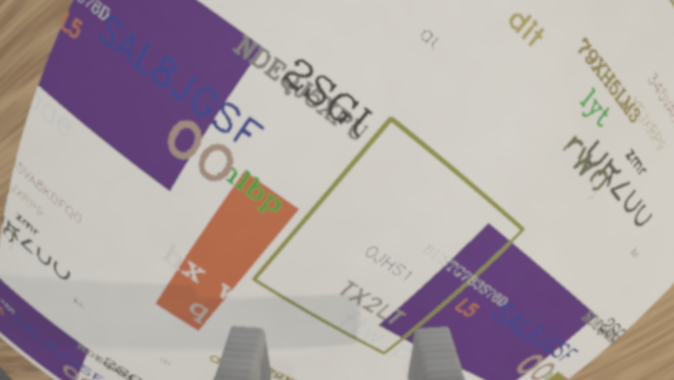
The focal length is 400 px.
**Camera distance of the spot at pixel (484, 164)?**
Roughly 92 millimetres.

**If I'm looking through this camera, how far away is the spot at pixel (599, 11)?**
Roughly 75 millimetres.

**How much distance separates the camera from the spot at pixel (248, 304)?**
Roughly 113 millimetres.

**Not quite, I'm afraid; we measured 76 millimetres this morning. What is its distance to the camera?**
76 millimetres.

